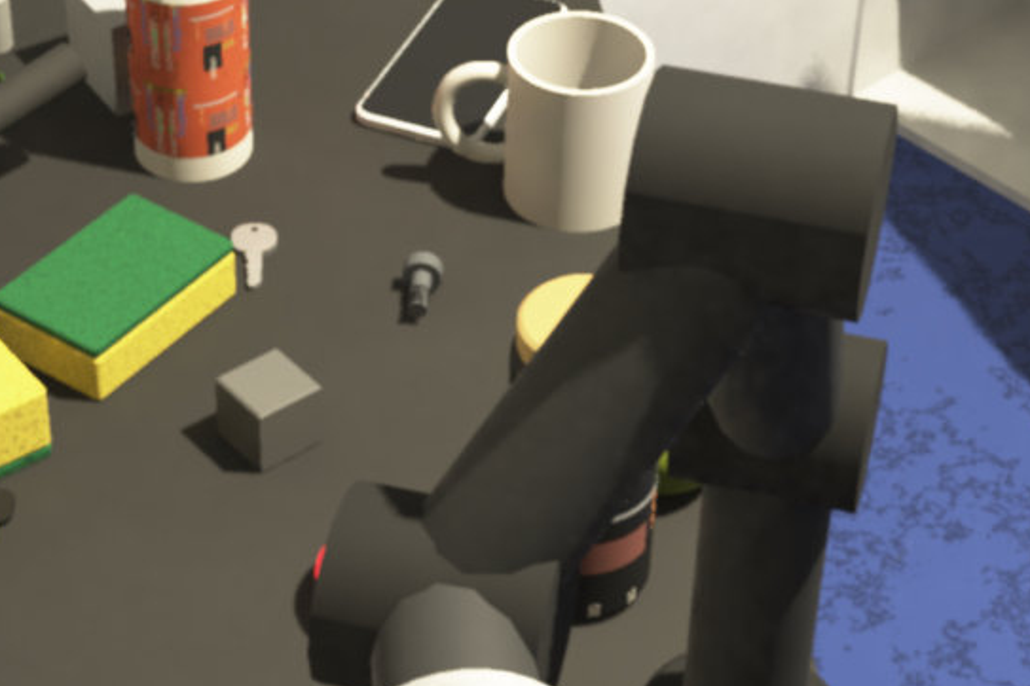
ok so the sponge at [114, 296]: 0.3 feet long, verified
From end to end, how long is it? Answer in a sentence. Along its longest axis, the sponge at [114, 296] measures 0.3 feet.
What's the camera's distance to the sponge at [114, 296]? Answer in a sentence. The depth at the sponge at [114, 296] is 3.6 feet.
